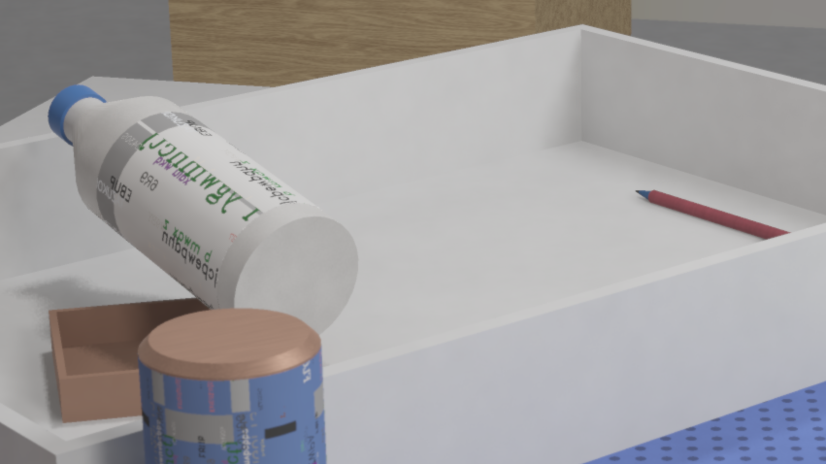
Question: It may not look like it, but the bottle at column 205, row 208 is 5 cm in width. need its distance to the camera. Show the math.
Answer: True size ≈ 5.0 cm (your figure)
Opposite edges: (155, 263), (237, 150)
Size in pixels = sqrt((237 - 155)^2 + (263 - 150)^2) = 140 px
Focal length ≈ 2470 px
Depth = focal length * true size / size in pixels = 2470 * 5.0 / 140 = 88.2 cm
